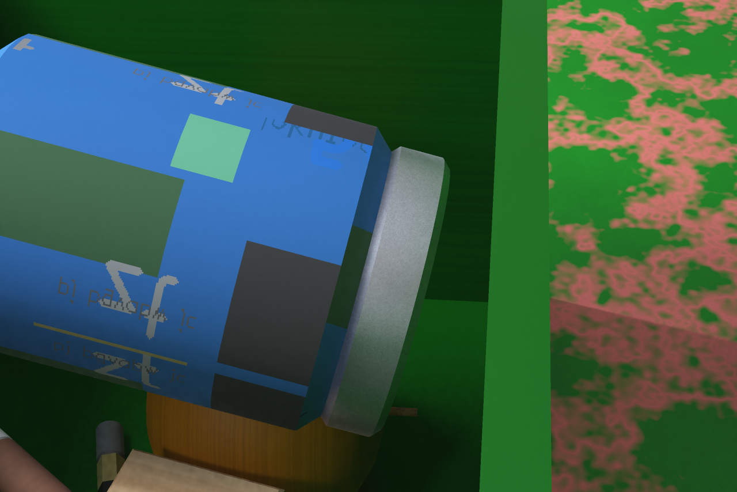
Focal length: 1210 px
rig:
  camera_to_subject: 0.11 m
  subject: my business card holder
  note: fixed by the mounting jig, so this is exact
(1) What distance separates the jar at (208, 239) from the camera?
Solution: 0.265 m
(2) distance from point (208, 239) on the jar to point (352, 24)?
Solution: 0.141 m
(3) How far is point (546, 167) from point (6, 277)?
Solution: 0.121 m
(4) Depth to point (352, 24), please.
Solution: 0.384 m
